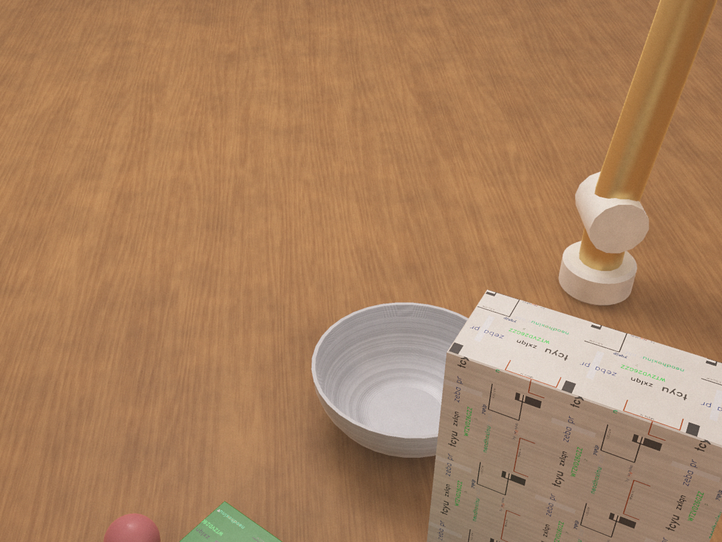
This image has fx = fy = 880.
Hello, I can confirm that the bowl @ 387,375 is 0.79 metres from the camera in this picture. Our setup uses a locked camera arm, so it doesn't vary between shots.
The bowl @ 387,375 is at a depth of 0.79 metres.
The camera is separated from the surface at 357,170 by 1.092 metres.
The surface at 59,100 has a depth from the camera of 1.232 metres.
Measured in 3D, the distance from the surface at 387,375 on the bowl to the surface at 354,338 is 0.046 metres.
